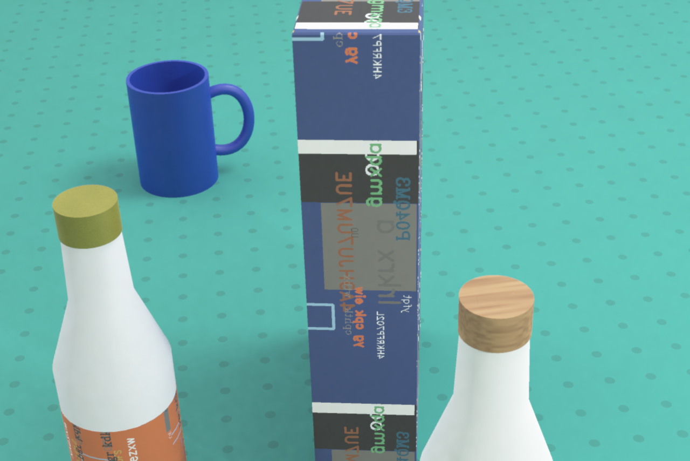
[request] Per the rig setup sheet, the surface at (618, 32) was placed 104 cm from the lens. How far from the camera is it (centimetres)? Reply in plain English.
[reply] The z-distance from the camera to the surface at (618, 32) is 104 cm.
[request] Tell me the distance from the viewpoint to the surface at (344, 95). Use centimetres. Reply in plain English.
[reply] In camera coordinates, the surface at (344, 95) has a depth of 42 cm.
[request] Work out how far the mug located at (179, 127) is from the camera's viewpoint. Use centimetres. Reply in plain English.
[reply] The range from the camera to the mug located at (179, 127) is 78 cm.
